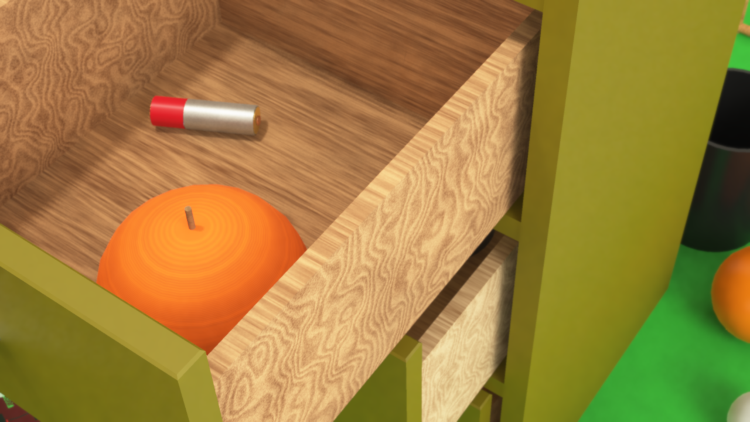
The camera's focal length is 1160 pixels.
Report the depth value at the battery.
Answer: The battery sits about 54 cm away.
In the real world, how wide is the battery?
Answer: It measures about 1.4 cm.
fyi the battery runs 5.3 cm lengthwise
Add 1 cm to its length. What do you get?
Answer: That would be 6.3 cm.
